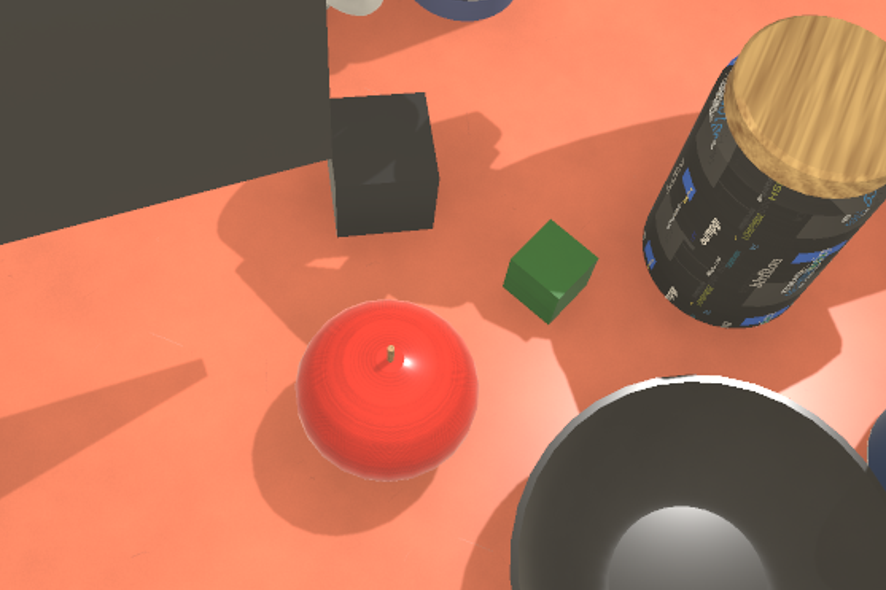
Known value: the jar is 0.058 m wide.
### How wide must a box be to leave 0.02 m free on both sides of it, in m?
0.098 m

